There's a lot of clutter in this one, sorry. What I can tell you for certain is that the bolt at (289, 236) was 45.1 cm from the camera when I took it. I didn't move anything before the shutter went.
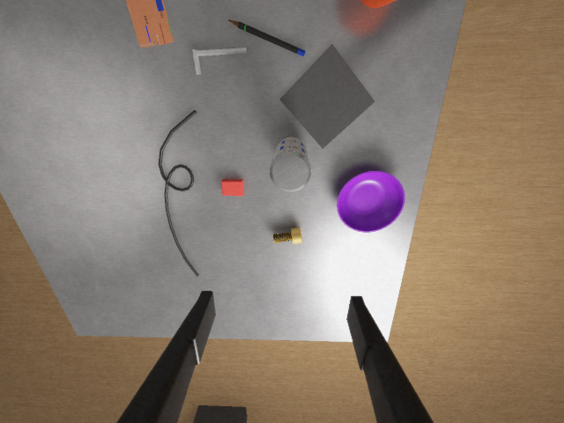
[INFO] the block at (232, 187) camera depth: 42.3 cm
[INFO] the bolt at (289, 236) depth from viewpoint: 45.1 cm
